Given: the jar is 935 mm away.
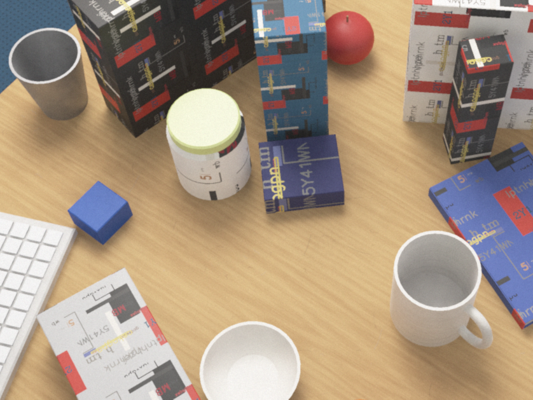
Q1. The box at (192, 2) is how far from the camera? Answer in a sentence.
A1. Measured from the camera, the box at (192, 2) is 973 mm away.

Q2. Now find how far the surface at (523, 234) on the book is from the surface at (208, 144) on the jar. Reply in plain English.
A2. Straight-line distance, the surface at (208, 144) on the jar to the surface at (523, 234) on the book: 342 mm.

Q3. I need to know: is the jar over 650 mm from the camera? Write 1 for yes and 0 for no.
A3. 1

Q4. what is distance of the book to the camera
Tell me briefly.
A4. The book sits 987 mm from the camera.

